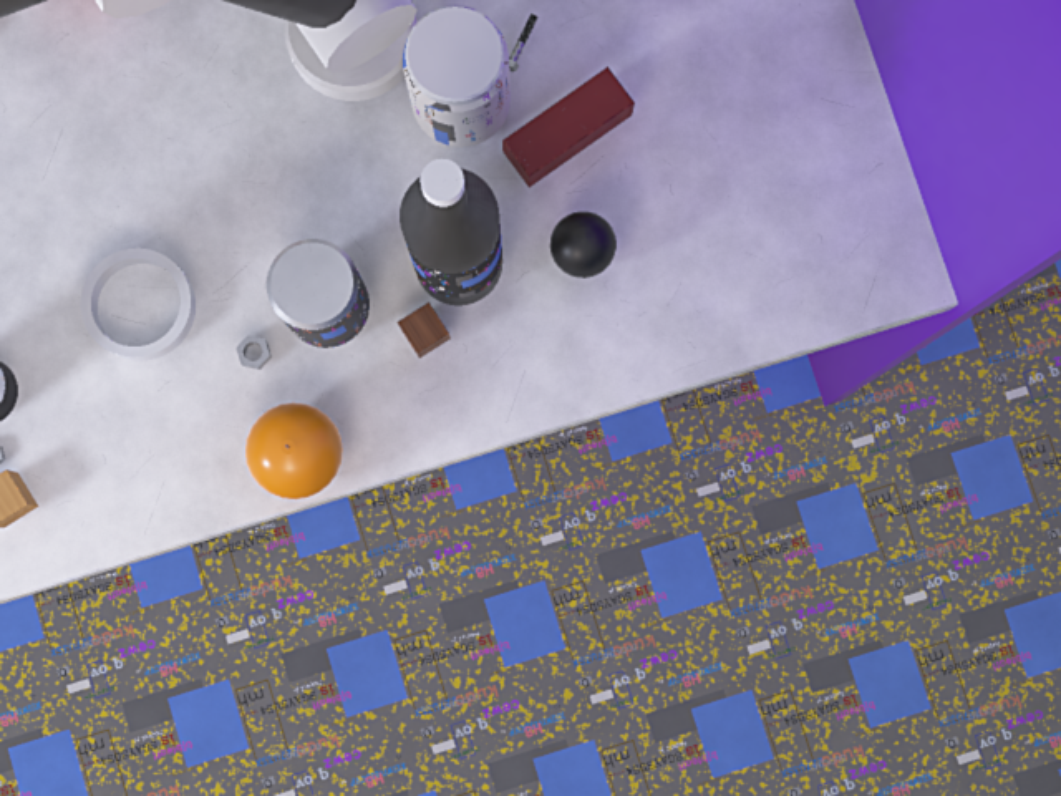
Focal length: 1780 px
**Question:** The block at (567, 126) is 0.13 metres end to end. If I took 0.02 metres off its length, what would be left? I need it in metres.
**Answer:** 0.11 metres

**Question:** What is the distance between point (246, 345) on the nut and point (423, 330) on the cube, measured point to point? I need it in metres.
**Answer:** 0.17 metres

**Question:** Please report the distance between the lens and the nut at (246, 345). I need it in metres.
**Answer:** 1.72 metres

